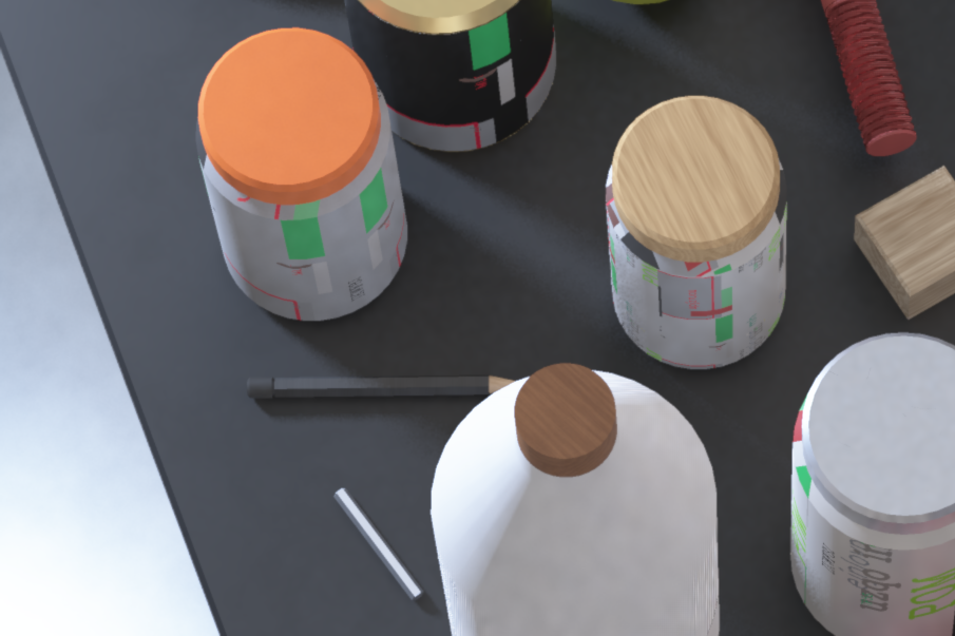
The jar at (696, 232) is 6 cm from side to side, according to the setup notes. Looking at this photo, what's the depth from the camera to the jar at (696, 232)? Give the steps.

Real span = 6.0 cm, as given
Edge pixels: (608, 232), (785, 232)
Span in pixels = 785 - 608 = 177 px
Focal length ~ 4920 px
Depth = focal length * real span / span in pixels = 4920 * 6.0 / 177 = 166.8 cm
